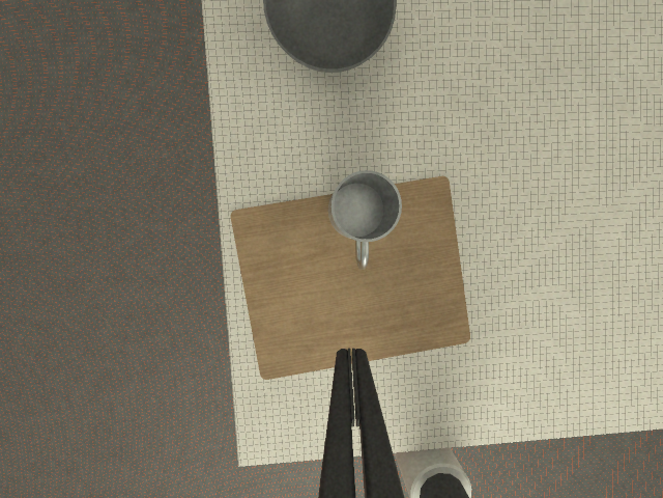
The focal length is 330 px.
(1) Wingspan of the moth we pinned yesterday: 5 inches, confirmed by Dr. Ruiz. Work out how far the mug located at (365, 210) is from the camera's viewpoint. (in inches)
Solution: approximately 17.9 inches
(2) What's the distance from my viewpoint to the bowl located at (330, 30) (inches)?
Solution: approximately 17.3 inches
